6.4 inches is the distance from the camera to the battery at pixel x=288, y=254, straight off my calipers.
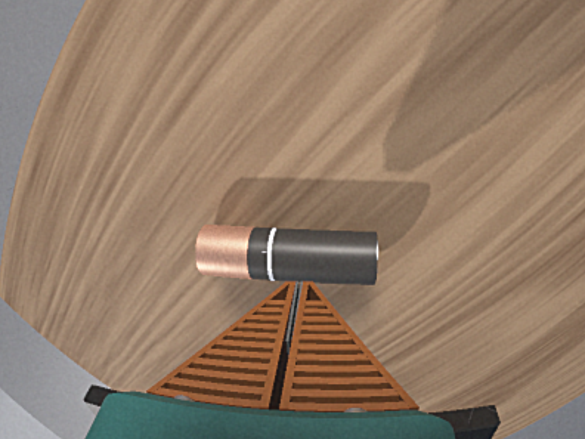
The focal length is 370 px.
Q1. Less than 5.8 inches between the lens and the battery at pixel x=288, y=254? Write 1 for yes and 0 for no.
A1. 0

